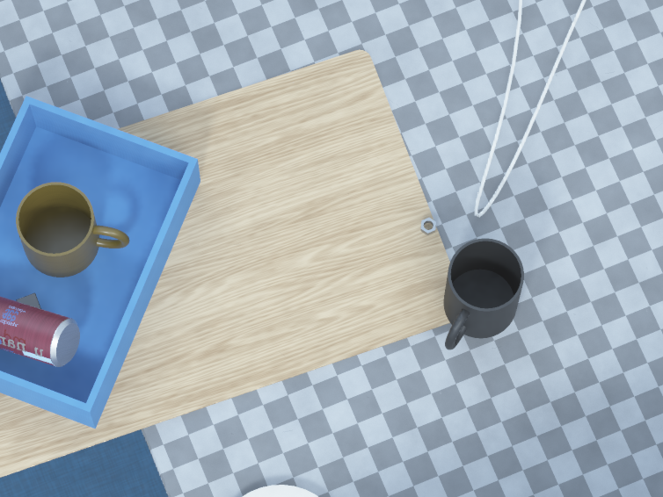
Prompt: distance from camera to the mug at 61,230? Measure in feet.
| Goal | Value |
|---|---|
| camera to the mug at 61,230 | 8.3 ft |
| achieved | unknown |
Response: 9.8 ft

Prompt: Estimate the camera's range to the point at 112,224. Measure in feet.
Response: 9.8 ft

